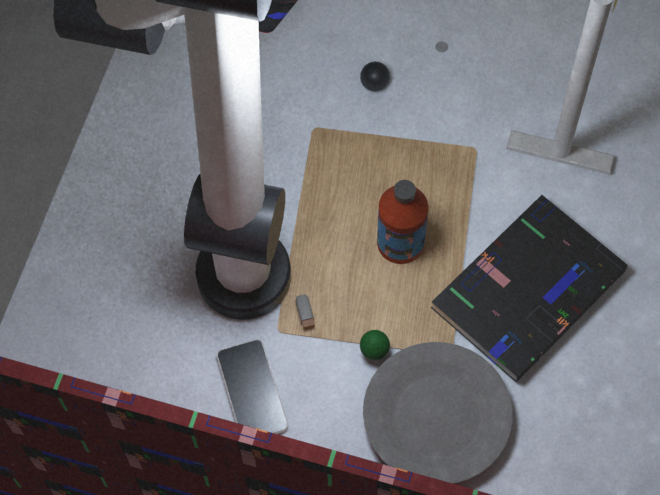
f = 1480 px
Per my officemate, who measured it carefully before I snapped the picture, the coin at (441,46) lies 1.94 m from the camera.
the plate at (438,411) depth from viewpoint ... 1.73 m
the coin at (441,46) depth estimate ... 1.94 m
